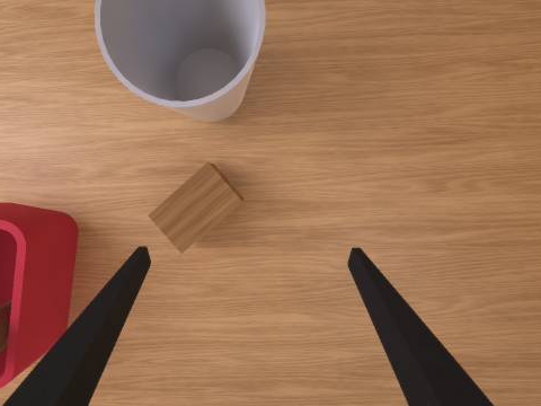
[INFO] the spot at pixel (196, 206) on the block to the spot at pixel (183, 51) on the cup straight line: 12.6 centimetres
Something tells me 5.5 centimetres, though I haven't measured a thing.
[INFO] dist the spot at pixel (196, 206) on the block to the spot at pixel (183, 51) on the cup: 12.6 centimetres
